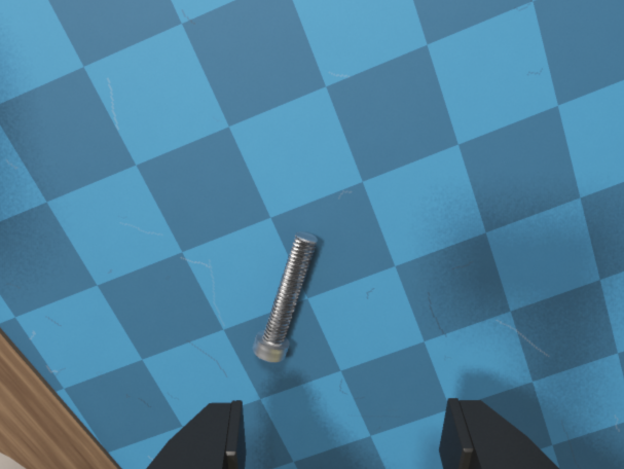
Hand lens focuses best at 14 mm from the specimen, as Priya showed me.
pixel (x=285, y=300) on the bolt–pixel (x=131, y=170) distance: 51 mm.
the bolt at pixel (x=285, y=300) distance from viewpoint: 152 mm.
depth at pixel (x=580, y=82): 140 mm.
